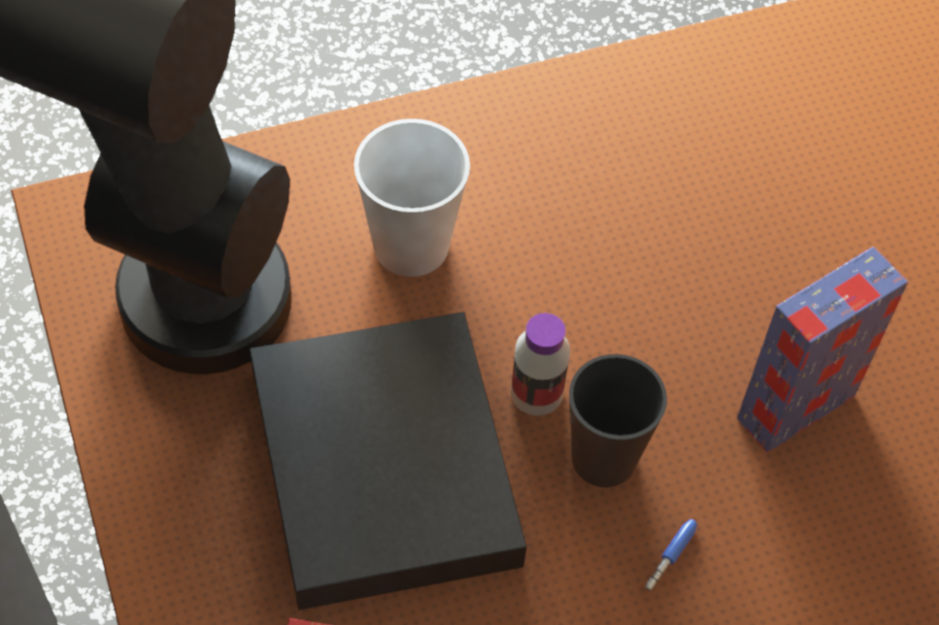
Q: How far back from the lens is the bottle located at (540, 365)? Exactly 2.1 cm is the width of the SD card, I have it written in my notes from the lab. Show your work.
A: Actual size ~ 4.2 cm
Endpoints: (513, 360), (567, 368)
Size in the image = sqrt((567 - 513)**2 + (368 - 360)**2) = 55 px
Focal length ~ 1730 px
Depth = focal length * actual size / size in the image = 1730 * 4.2 / 55 = 132.1 cm
